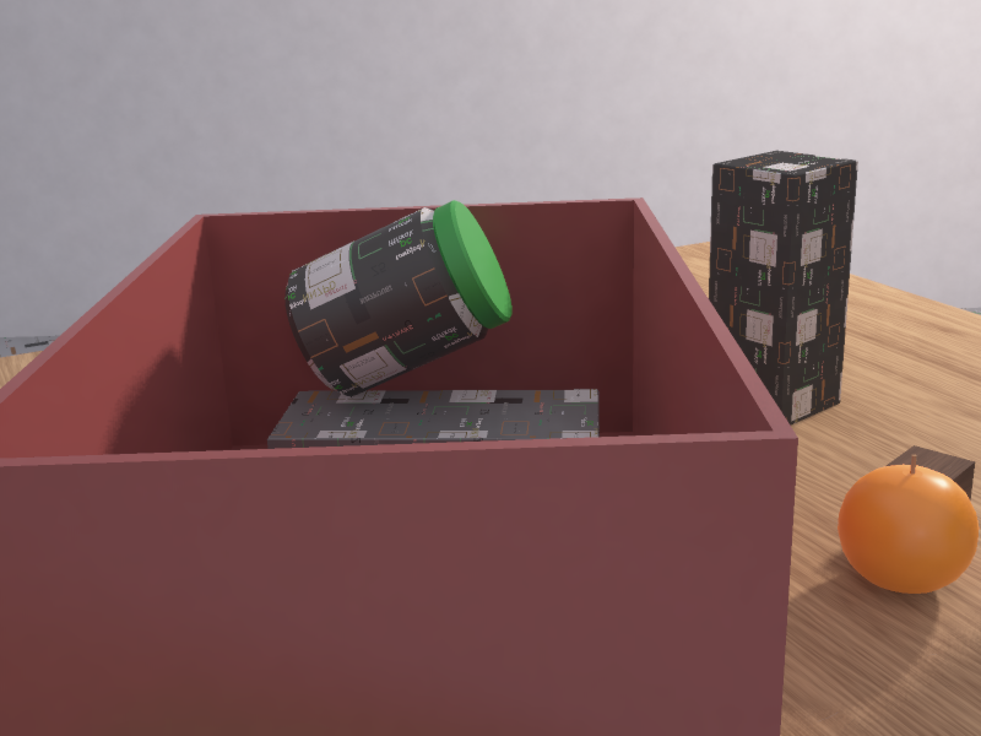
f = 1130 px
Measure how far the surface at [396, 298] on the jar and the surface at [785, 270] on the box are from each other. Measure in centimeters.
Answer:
28.5 cm
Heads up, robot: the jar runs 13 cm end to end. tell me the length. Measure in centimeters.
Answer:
13 cm
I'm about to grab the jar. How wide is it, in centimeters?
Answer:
8.3 cm
